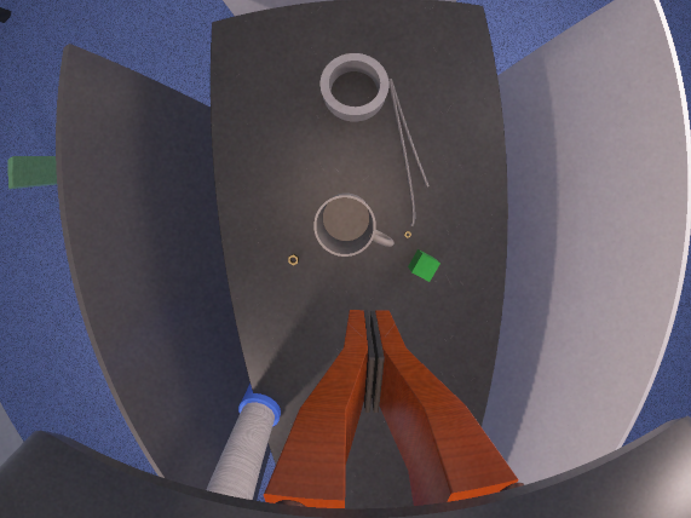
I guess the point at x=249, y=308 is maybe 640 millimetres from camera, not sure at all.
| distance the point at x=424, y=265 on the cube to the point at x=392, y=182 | 143 millimetres |
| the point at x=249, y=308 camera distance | 535 millimetres |
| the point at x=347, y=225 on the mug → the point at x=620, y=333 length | 580 millimetres |
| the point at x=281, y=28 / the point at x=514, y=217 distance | 831 millimetres |
